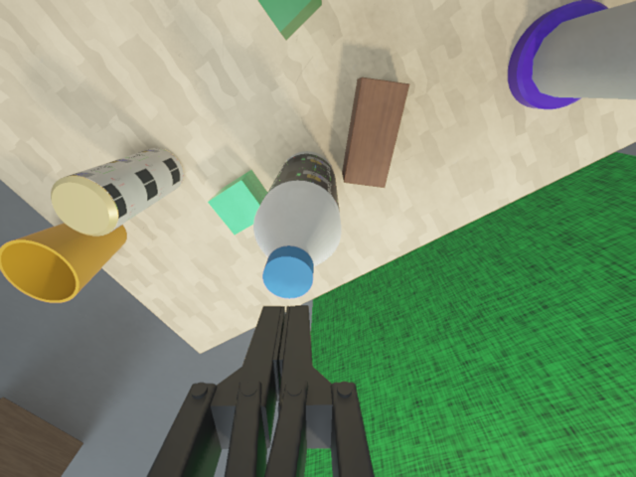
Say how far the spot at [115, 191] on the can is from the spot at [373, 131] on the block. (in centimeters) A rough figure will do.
24cm

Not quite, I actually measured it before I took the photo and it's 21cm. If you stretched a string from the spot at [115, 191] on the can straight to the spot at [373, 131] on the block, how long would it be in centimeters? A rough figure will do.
21cm

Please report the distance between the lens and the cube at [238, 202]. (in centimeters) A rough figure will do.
28cm

